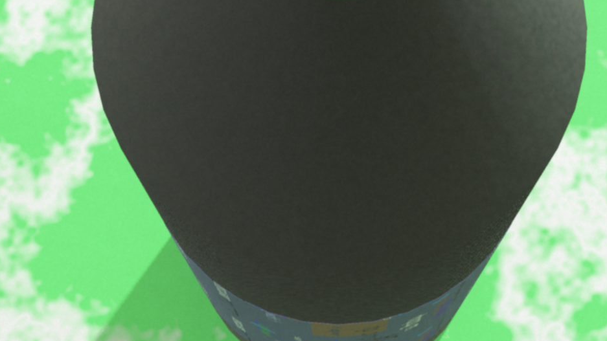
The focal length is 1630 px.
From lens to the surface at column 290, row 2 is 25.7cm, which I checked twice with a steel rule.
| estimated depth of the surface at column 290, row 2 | 25.7cm |
